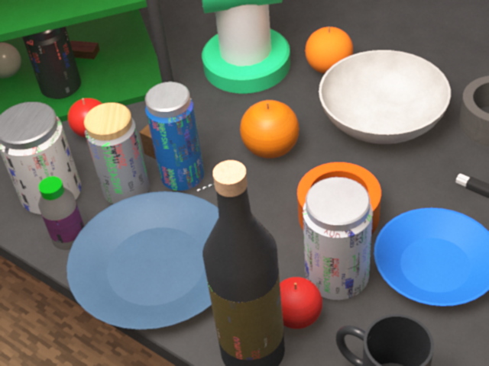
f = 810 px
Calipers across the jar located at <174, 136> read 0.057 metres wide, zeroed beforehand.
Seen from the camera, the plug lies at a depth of 1.019 metres.
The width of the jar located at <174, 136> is 0.057 metres.
